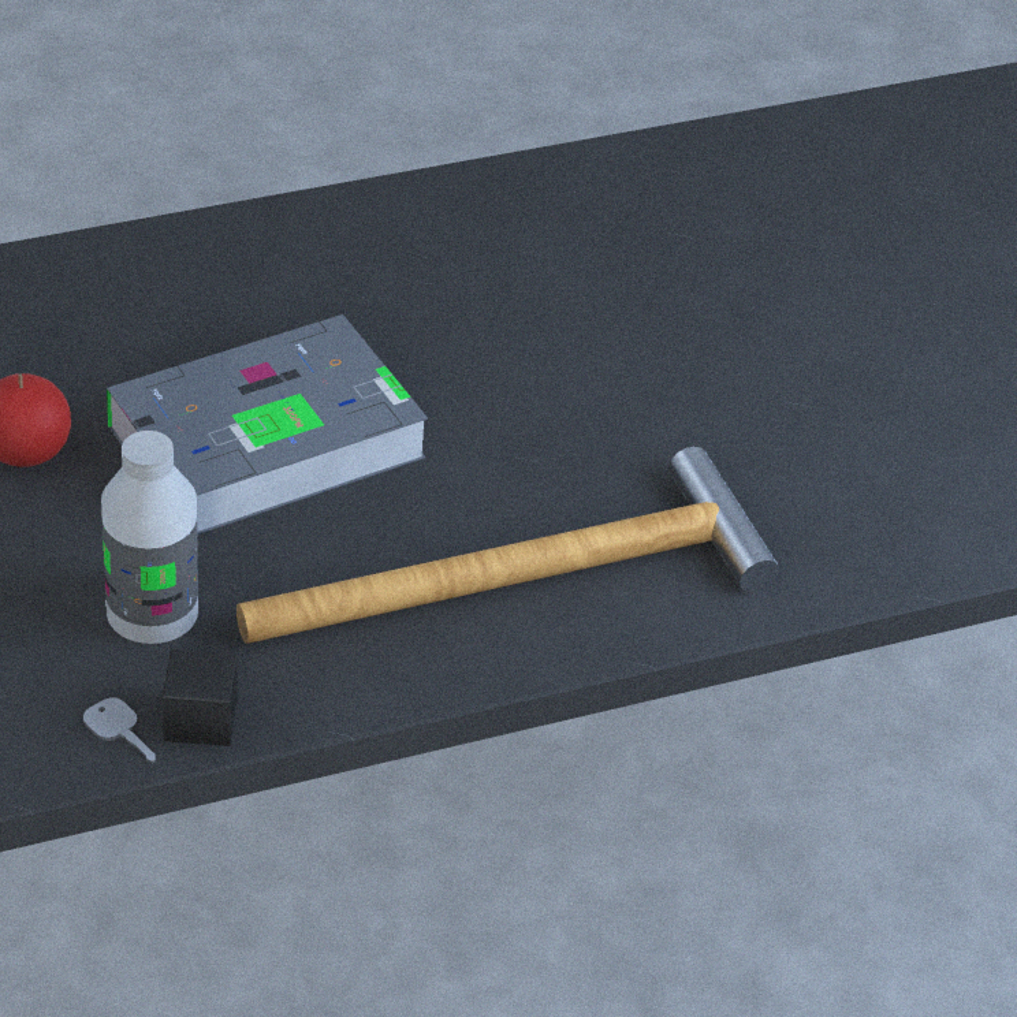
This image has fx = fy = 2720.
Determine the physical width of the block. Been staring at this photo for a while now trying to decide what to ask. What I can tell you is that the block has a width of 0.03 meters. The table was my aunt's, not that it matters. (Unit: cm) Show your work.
Physical size = 3.0 cm (as stated)
No estimate is needed, so the answer is 3.0 cm.
